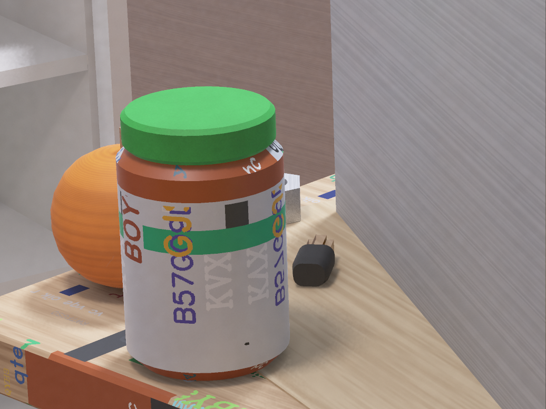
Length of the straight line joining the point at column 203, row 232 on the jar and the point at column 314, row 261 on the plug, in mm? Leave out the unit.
130
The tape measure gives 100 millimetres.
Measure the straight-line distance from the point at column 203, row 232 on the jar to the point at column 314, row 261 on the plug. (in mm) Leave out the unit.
100
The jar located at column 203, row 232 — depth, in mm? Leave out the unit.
816
